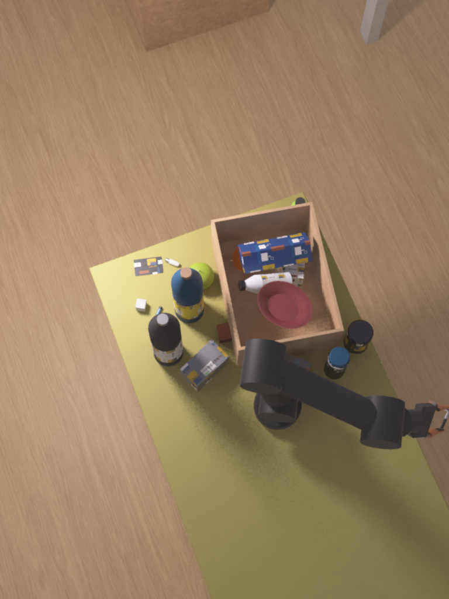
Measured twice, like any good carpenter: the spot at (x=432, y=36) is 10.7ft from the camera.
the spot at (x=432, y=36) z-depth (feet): 10.7
